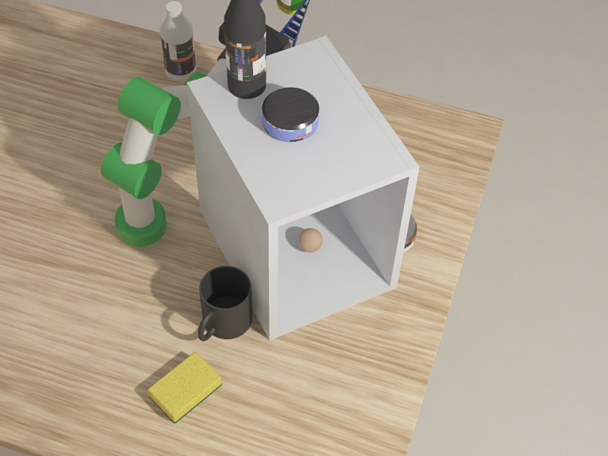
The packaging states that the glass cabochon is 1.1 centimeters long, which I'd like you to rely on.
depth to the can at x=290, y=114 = 146 centimeters.
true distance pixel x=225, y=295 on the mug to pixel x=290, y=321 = 12 centimeters.
